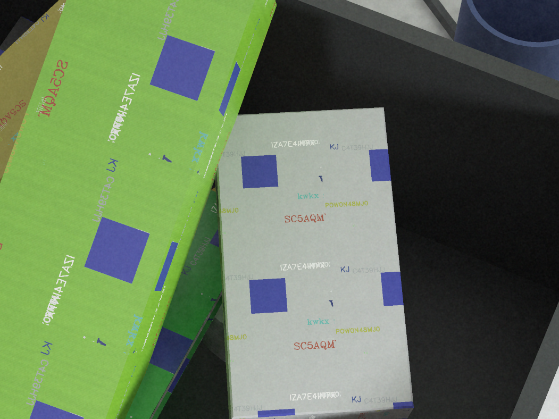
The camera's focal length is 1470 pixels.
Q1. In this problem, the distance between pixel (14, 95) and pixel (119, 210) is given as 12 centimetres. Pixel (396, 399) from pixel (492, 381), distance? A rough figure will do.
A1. 18 centimetres

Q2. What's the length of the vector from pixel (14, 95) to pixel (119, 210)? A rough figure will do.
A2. 12 centimetres

